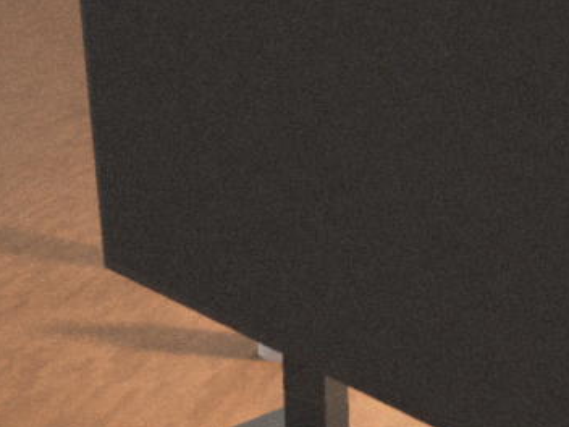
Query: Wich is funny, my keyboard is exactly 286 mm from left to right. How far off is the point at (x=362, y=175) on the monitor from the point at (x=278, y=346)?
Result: Just about 200 mm.
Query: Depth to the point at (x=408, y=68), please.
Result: 810 mm.
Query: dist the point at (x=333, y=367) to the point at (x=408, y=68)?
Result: Roughly 261 mm in a straight line.
